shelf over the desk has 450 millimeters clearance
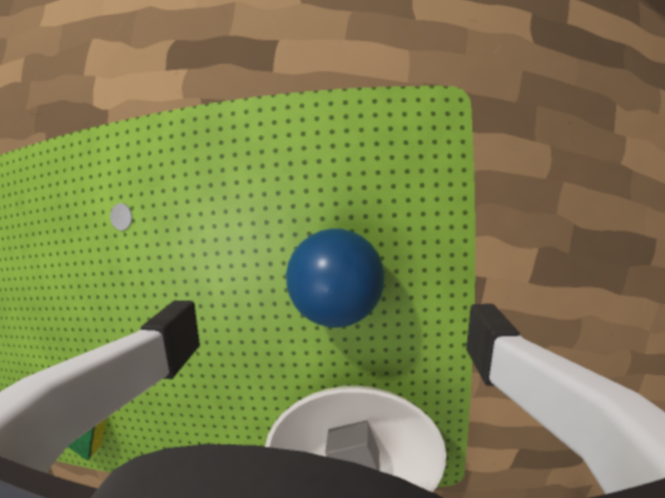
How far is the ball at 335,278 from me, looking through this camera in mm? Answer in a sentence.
That's 250 millimeters.
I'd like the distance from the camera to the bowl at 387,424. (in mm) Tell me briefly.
About 336 millimeters.
